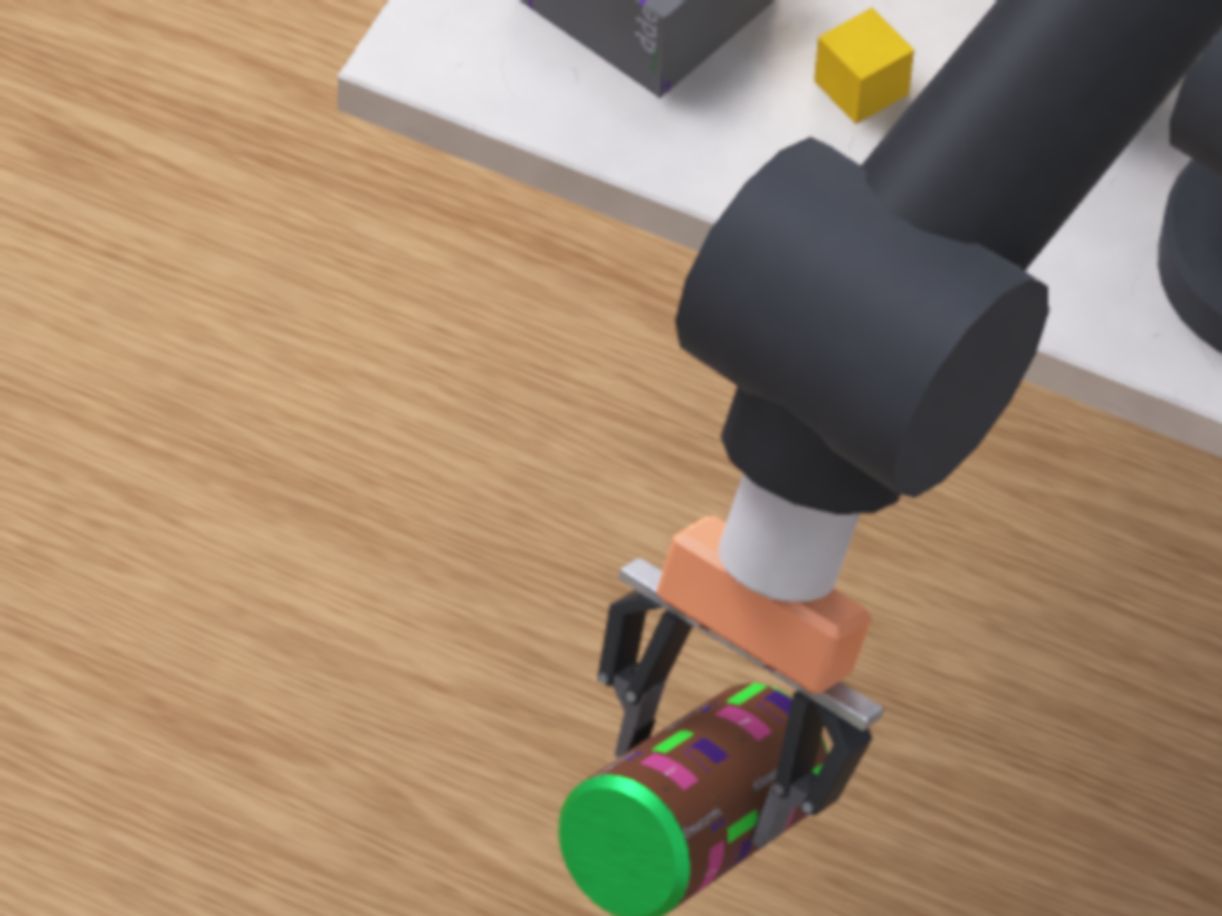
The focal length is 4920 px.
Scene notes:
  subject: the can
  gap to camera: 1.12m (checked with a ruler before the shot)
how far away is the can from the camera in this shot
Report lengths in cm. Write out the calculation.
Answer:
Depth: about 112.0 cm, as given
There's nothing to calculate: the depth is 112.0 cm.
